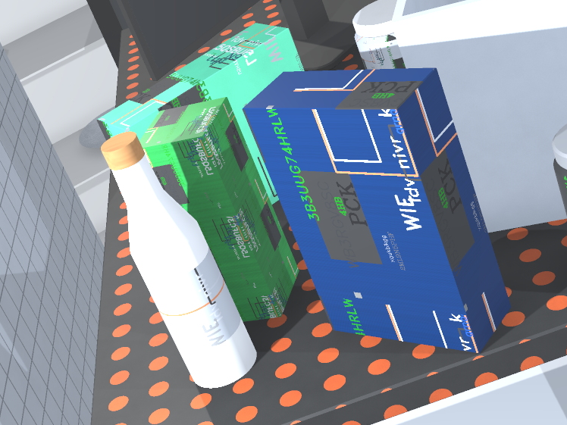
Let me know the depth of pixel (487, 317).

about 0.893 metres

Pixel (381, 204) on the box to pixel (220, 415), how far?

about 0.231 metres

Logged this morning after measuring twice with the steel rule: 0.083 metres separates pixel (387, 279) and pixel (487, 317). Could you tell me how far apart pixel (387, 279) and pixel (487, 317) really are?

0.083 metres

